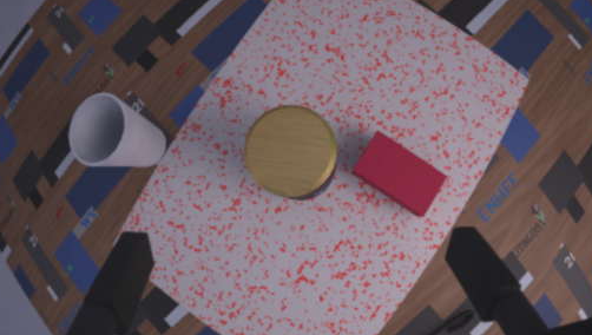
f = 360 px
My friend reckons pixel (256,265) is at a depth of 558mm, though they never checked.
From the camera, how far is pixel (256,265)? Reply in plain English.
Maybe 379mm.

